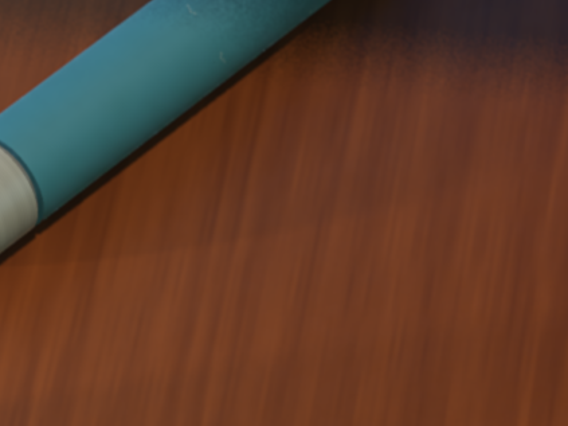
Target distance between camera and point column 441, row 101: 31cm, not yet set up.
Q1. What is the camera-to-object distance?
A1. approx. 55.8cm

